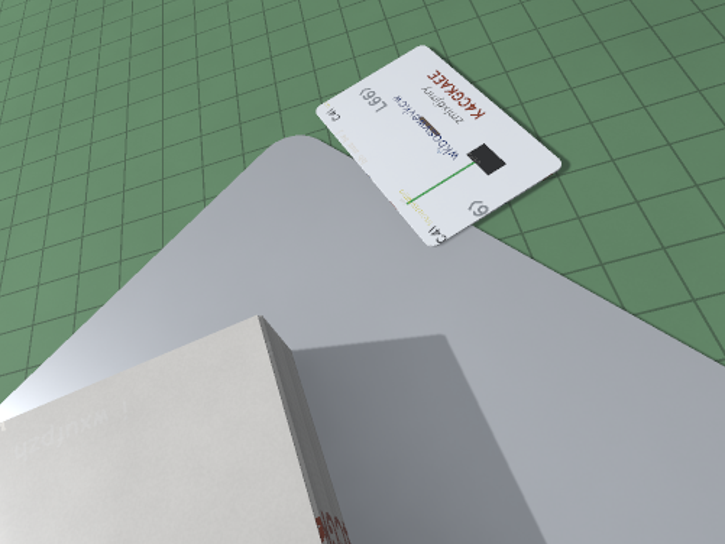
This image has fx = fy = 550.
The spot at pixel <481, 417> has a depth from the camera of 15.5 cm.
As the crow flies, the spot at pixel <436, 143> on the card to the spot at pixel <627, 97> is 6.8 cm.
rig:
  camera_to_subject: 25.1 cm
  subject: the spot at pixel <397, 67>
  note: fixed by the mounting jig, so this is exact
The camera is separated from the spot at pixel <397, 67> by 25.1 cm.
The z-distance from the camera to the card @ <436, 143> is 22.4 cm.
